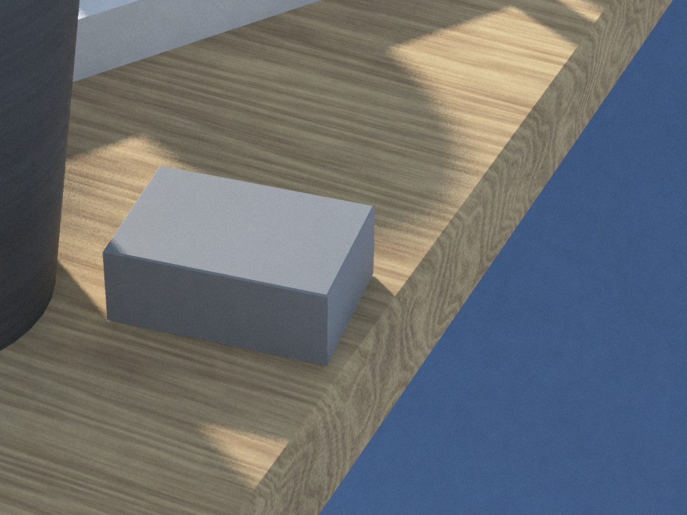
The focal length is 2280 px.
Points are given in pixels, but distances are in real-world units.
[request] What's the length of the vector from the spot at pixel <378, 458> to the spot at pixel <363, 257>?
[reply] approx. 89.1 cm
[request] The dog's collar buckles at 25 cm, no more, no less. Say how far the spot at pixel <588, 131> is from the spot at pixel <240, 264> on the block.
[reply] approx. 71.6 cm
